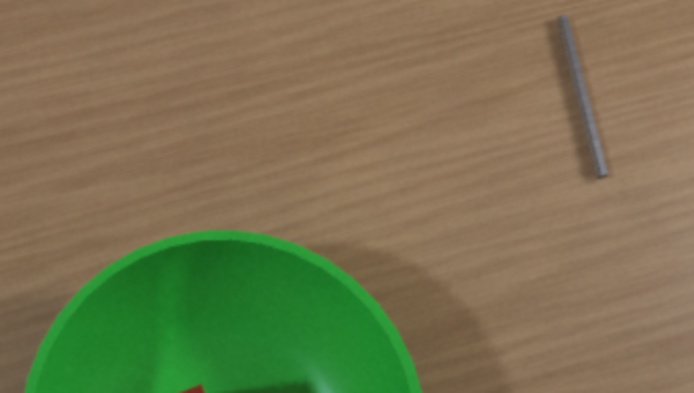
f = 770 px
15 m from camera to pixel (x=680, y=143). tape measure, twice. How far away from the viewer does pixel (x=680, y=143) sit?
Roughly 0.296 m. The 15 m figure must have the wrong number or unit.
